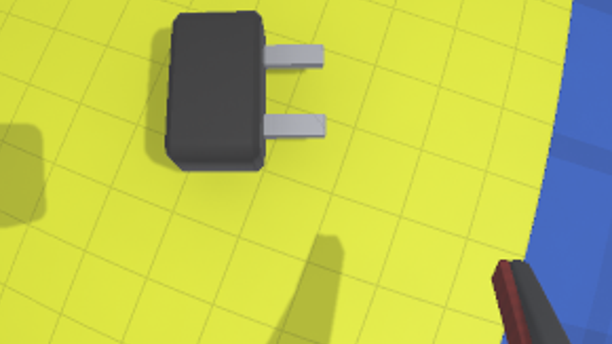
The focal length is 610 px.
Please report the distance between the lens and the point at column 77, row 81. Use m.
Around 0.193m.
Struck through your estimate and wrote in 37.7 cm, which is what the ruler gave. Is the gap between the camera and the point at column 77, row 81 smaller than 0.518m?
Yes.
